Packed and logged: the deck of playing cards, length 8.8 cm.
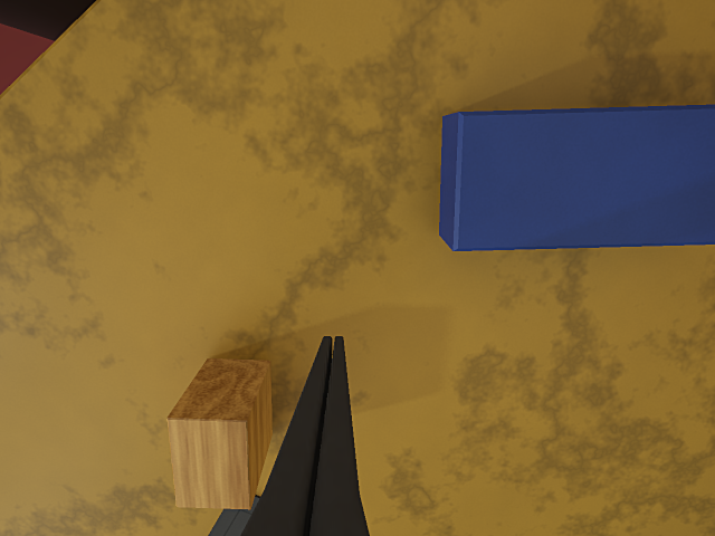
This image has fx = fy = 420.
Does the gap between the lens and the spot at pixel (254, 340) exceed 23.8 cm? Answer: No.
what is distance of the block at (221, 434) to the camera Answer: 14.1 cm.
